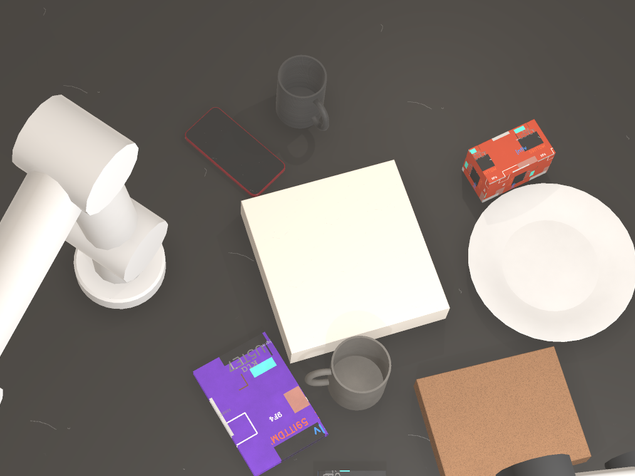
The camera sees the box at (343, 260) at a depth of 2.25 metres.
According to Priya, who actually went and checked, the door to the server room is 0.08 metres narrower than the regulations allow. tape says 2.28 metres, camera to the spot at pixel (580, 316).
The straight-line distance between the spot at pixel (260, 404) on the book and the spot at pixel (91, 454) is 0.25 metres.
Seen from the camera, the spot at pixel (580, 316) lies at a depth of 2.28 metres.
